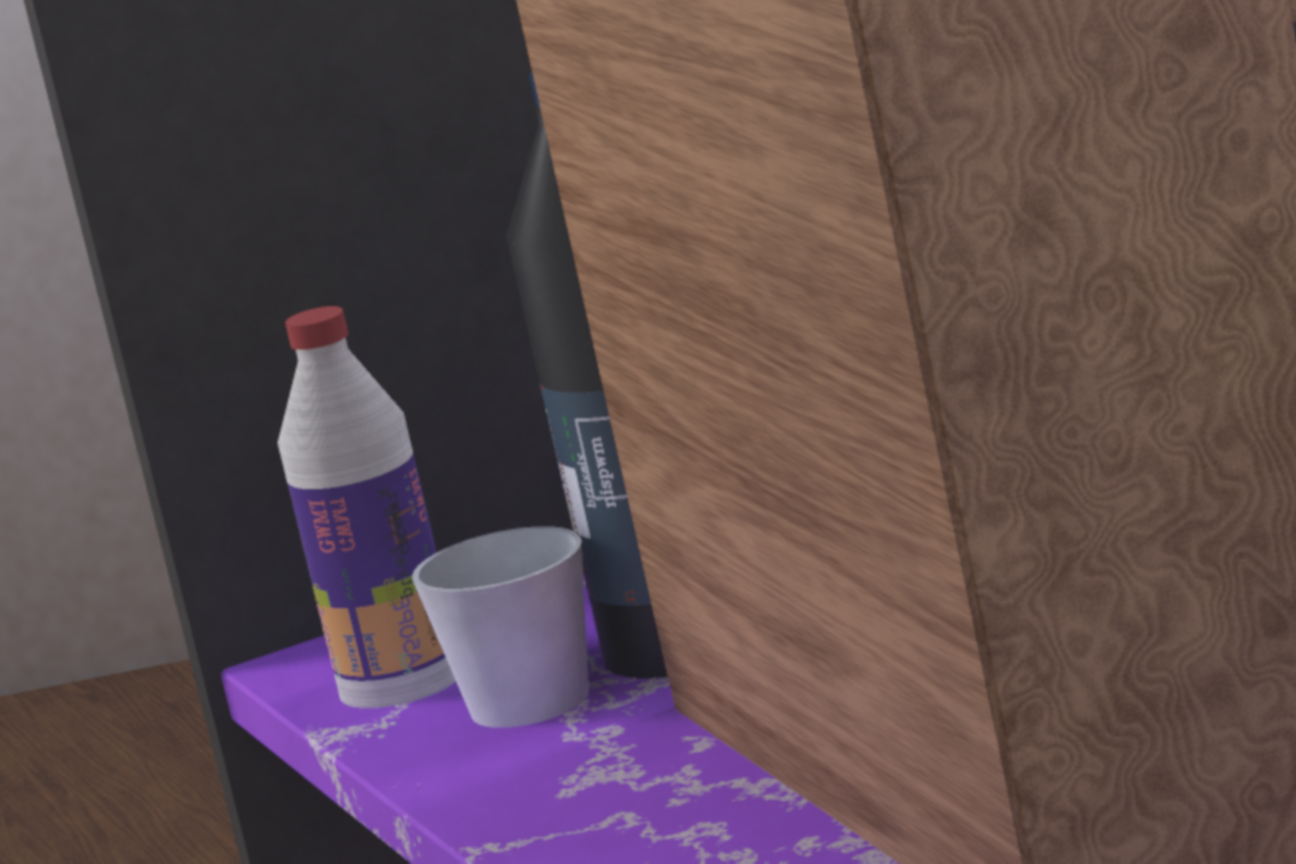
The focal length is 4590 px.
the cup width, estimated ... 0.07m
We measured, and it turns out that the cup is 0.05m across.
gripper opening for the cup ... 0.05m
